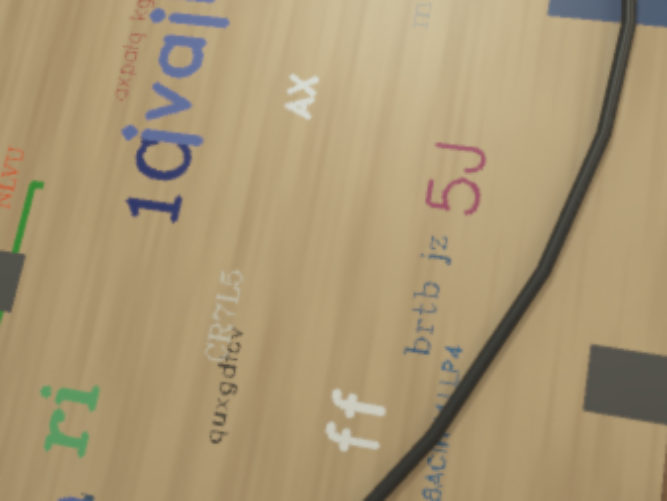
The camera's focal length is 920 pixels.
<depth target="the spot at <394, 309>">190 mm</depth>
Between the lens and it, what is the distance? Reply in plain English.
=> The distance between the lens and the spot at <394, 309> is 190 mm.
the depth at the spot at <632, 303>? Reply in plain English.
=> The range from the camera to the spot at <632, 303> is 181 mm.
